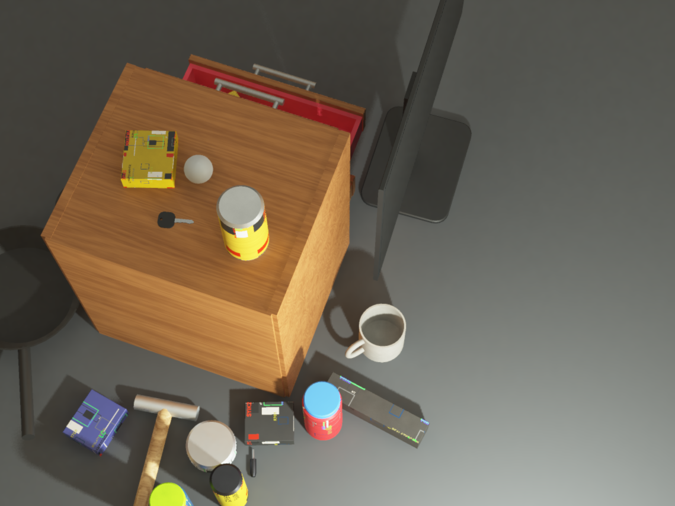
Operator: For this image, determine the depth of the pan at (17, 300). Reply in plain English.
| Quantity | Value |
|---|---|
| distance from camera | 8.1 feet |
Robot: Along the camera's viewing axis, the pan at (17, 300) is 8.1 feet out.
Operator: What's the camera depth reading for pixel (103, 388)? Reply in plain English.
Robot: The distance between the lens and pixel (103, 388) is 7.9 feet.
